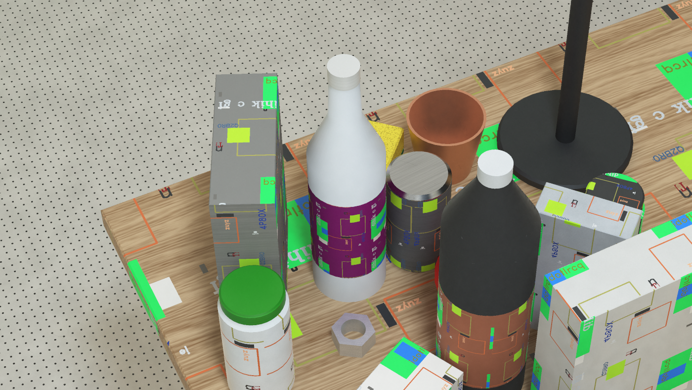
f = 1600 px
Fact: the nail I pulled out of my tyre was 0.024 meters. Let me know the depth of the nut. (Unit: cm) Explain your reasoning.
Actual span ≈ 4.3 cm
Edge pixels: (331, 335), (375, 335)
Apparent span = 375 - 331 = 44 px
Depth = focal length × actual span / apparent span = 1600 × 4.3 / 44 = 156.4 cm
